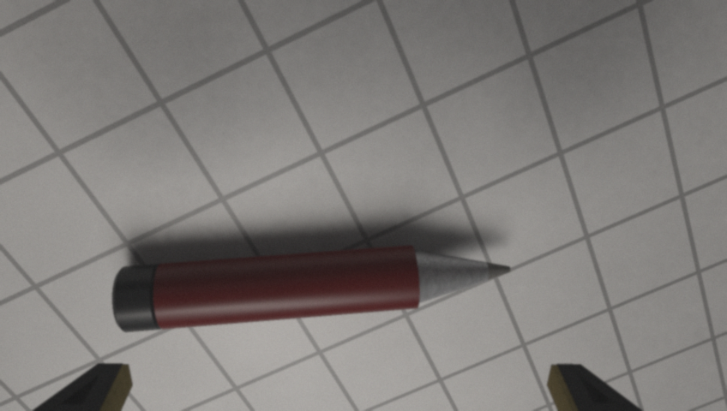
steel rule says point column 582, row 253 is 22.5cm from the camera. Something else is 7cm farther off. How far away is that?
29.5cm

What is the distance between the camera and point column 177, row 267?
19.7cm

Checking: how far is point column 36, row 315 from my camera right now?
21.3cm

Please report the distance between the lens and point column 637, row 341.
24.7cm

